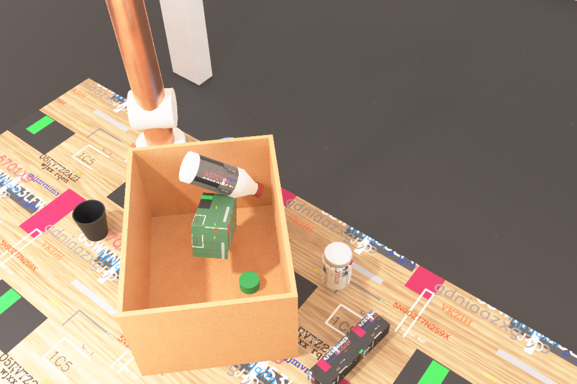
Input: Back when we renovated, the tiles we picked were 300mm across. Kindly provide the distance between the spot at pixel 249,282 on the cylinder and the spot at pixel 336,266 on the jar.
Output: Roughly 189mm.
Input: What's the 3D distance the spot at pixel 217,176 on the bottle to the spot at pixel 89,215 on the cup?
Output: Roughly 376mm.
